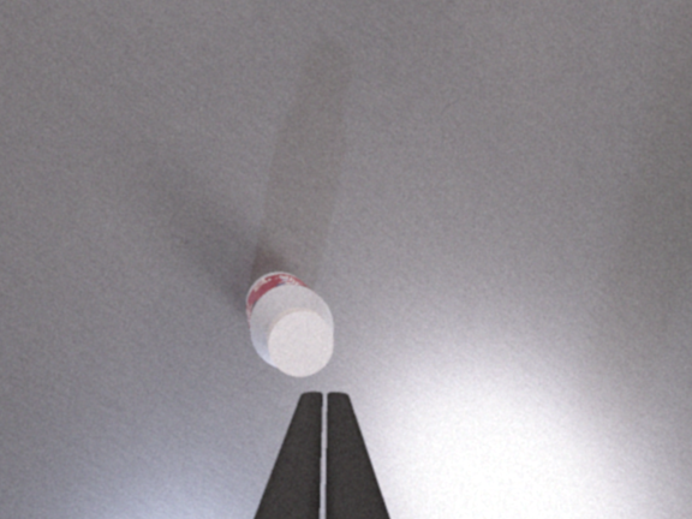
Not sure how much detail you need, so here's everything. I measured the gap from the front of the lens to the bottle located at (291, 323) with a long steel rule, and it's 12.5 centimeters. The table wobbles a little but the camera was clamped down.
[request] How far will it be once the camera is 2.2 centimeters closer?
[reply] 10.3 centimeters
